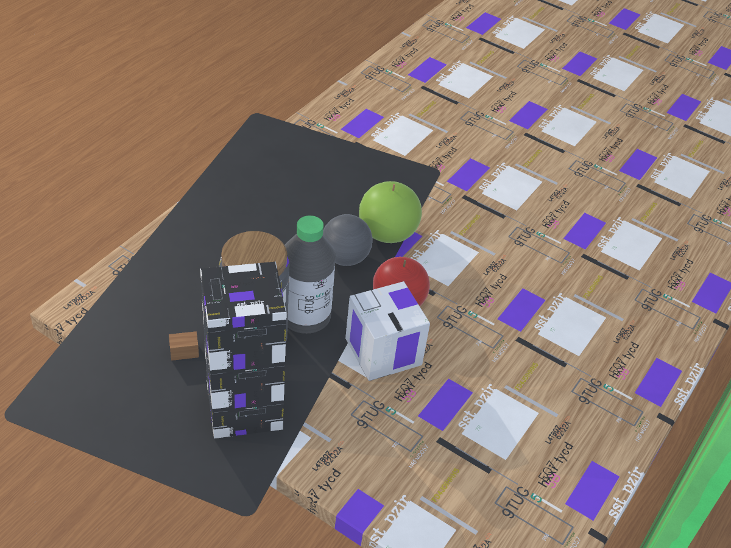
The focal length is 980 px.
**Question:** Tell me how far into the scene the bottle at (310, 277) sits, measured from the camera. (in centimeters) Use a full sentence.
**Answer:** Along the camera's viewing axis, the bottle at (310, 277) is 112.4 centimeters out.

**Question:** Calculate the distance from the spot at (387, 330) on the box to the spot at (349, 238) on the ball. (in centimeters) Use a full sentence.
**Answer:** The straight-line distance between the spot at (387, 330) on the box and the spot at (349, 238) on the ball is 17.4 centimeters.

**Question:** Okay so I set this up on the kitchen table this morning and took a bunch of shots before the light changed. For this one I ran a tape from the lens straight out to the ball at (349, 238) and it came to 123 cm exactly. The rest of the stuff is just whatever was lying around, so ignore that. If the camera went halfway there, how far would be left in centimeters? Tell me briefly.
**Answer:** That would be 61.5 centimeters.

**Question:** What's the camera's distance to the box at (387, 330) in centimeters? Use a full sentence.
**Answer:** In camera coordinates, the box at (387, 330) has a depth of 110.1 centimeters.

